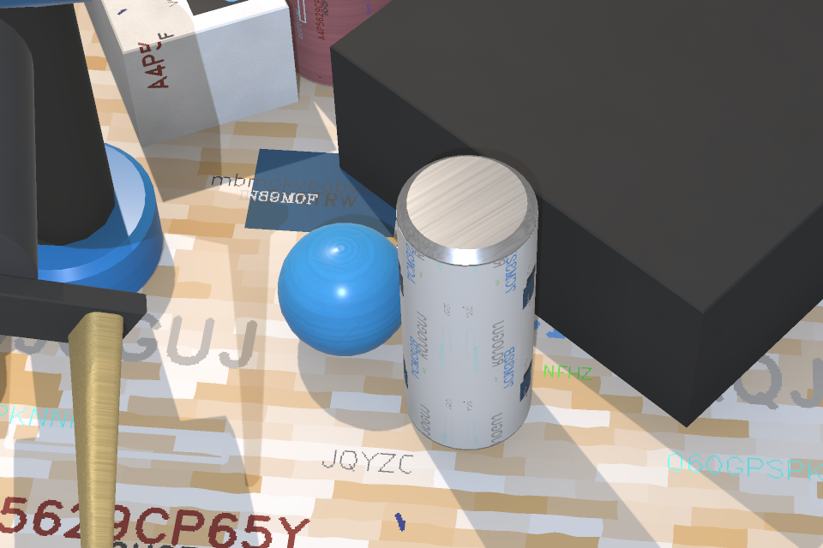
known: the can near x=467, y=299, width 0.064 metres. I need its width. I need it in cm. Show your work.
Real span = 6.4 cm (given)
Answer: 6.4 cm
